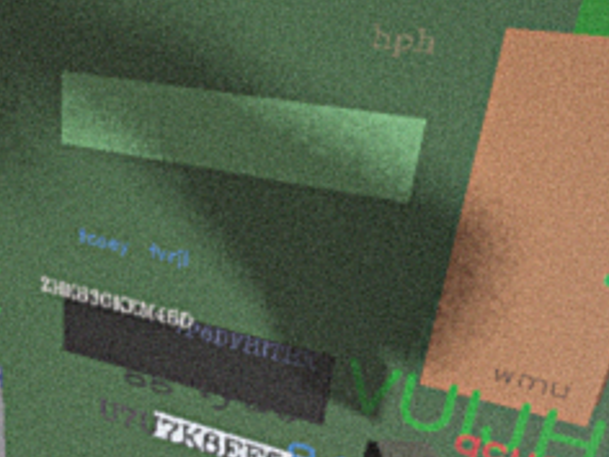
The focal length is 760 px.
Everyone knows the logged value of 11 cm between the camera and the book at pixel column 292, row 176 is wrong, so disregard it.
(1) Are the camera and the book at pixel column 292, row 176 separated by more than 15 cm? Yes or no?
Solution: No.
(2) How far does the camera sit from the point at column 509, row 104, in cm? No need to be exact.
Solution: 11 cm.
